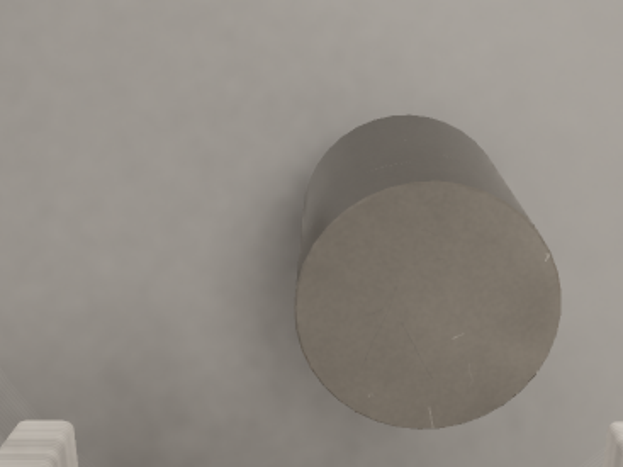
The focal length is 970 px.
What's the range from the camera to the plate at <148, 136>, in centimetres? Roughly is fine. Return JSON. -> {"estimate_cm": 19}
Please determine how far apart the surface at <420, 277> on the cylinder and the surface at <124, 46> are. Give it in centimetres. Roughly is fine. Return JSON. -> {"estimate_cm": 8}
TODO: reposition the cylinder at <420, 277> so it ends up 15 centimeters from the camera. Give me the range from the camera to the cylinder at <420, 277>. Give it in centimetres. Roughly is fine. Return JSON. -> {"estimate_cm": 14}
